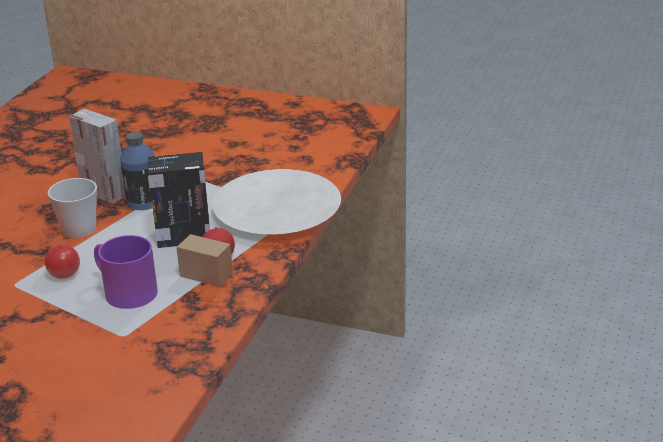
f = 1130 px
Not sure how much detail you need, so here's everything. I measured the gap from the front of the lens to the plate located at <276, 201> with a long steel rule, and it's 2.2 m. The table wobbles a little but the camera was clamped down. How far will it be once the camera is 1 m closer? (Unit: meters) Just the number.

1.2

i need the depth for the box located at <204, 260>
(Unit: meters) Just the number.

1.95

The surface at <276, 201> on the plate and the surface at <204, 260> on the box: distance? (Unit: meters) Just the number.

0.3

